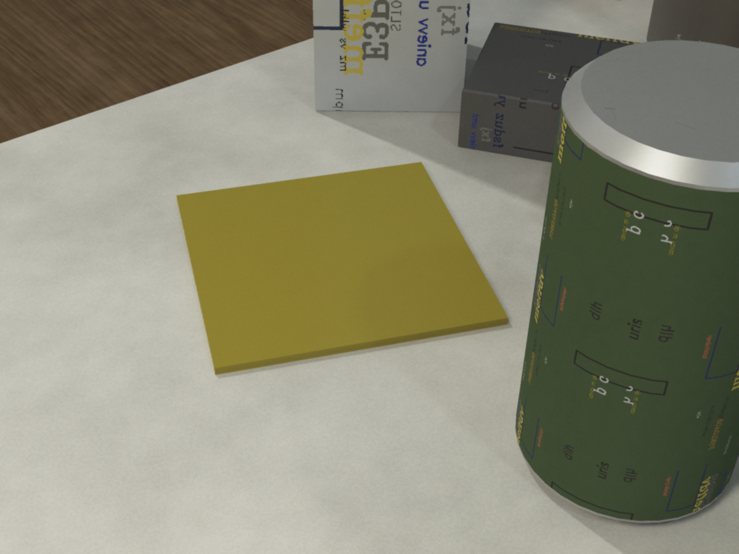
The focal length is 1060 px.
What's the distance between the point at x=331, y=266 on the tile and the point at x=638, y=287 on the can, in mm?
That's roughly 160 millimeters.
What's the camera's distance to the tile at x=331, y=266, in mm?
390 millimeters or so.
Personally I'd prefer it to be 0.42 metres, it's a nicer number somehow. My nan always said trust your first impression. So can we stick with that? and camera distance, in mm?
Approximately 390 millimeters.
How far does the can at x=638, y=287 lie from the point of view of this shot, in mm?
251 millimeters or so.
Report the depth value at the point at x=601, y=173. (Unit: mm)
Looks like 242 millimeters.
